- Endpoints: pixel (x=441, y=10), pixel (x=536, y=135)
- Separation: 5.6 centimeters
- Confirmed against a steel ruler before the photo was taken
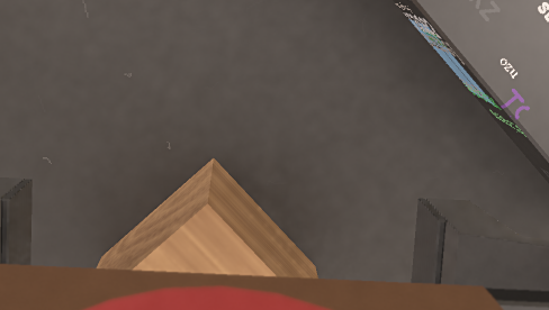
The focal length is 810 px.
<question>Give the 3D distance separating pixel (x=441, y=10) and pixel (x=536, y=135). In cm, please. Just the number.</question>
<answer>5.6</answer>
